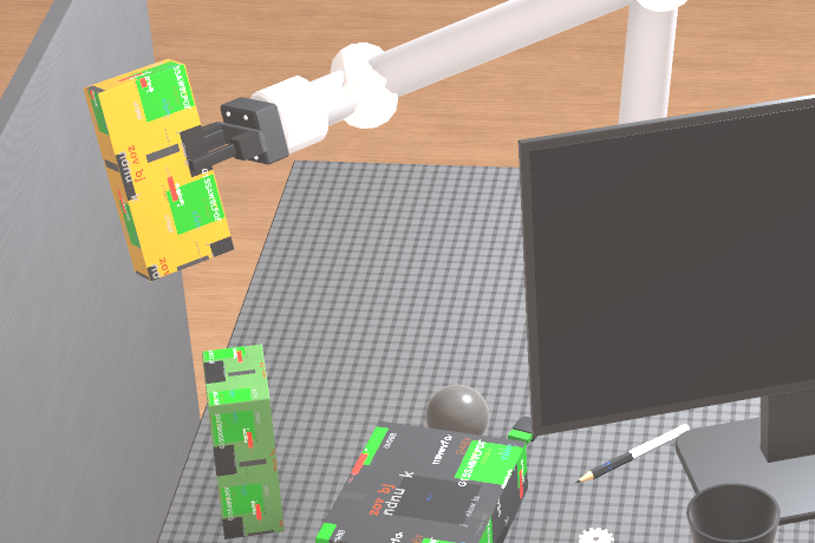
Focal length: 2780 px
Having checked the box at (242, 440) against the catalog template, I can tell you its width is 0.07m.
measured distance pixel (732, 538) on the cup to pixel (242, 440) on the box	0.57m.
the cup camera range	3.2m.
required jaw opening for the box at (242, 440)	0.07m.
